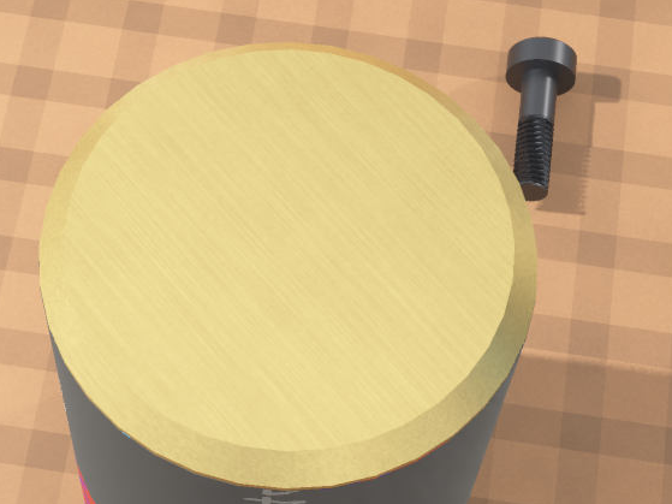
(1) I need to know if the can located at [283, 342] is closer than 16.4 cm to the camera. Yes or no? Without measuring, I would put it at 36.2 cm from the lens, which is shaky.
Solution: no
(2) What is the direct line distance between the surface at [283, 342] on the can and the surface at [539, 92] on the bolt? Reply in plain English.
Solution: About 15.5 cm.
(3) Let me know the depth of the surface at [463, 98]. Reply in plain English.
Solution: I'd estimate 41.1 cm.
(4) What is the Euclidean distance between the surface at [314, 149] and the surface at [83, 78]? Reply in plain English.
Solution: About 14.5 cm.
